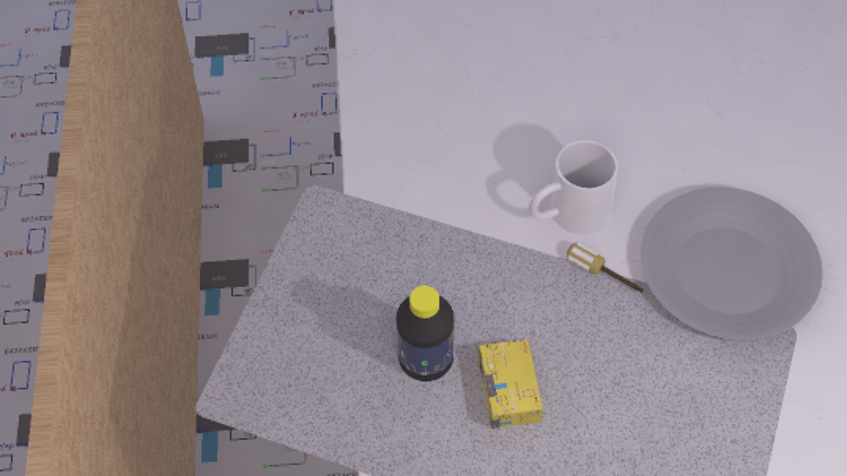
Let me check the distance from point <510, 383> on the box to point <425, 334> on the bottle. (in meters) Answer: 0.11
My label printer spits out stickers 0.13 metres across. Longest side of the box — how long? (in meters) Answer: 0.09
